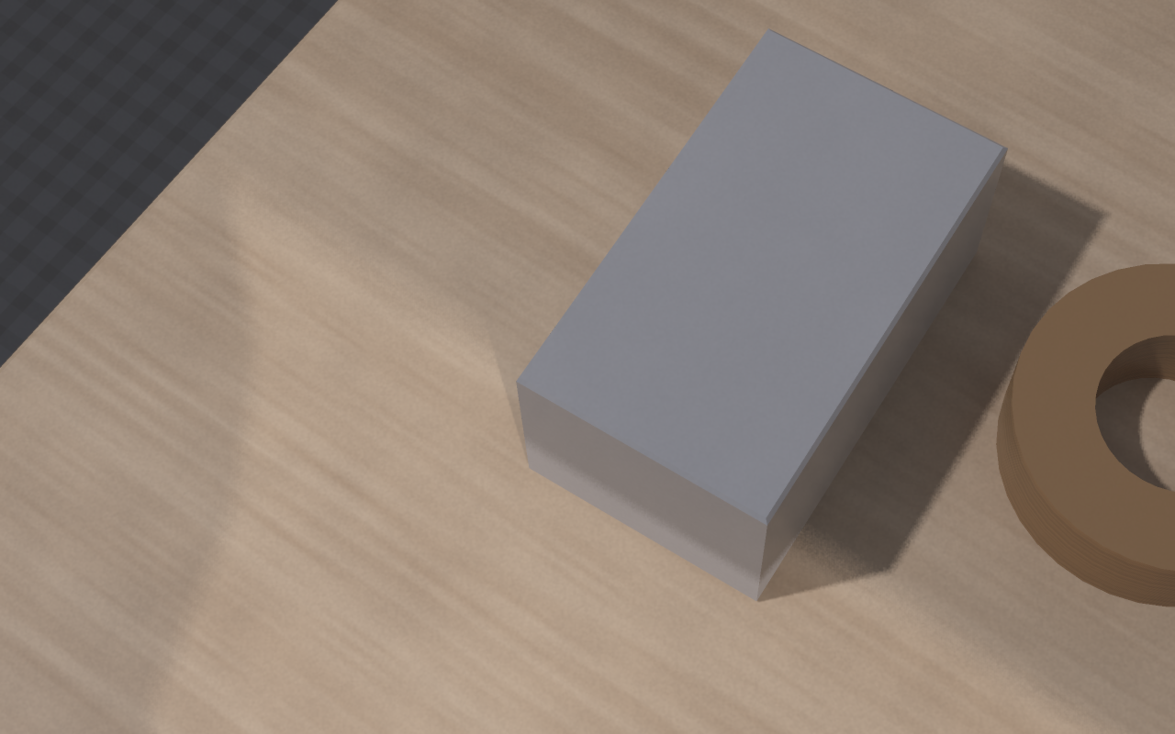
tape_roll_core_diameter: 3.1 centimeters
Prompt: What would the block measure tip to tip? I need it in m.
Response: 0.095

